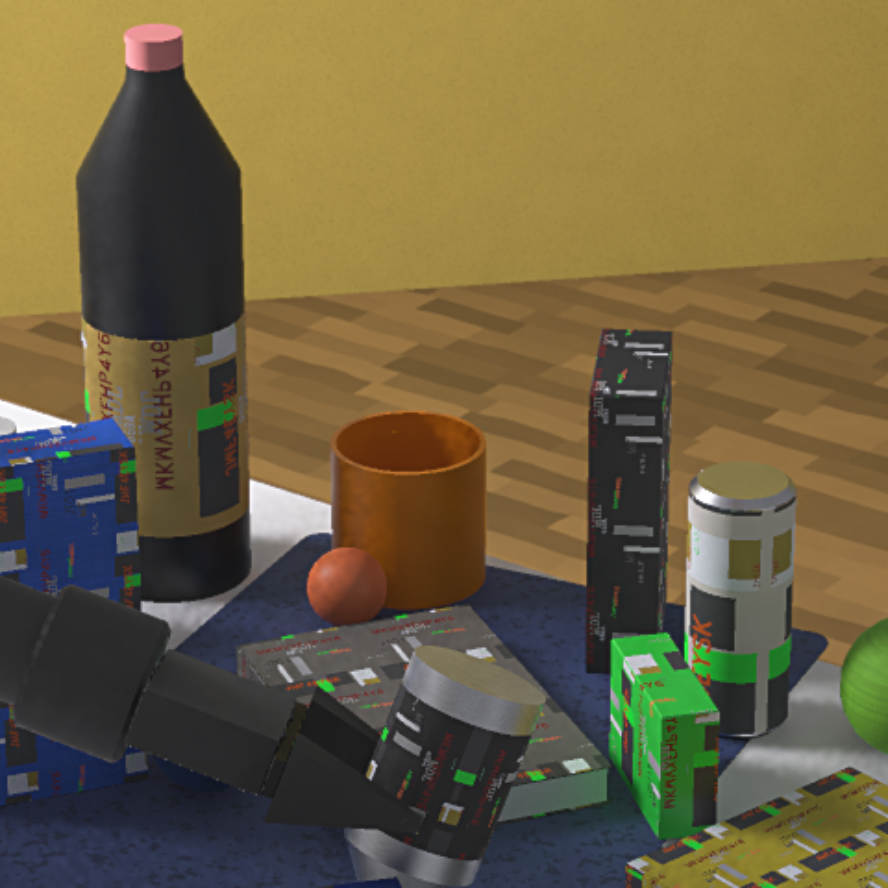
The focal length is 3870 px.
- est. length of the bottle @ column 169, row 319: 0.32 m.
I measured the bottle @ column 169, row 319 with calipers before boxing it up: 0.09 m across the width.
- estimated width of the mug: 0.09 m.
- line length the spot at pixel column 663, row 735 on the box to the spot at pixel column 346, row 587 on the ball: 0.27 m.
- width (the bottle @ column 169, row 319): 0.09 m.
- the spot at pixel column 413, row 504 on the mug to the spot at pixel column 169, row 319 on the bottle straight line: 0.17 m.
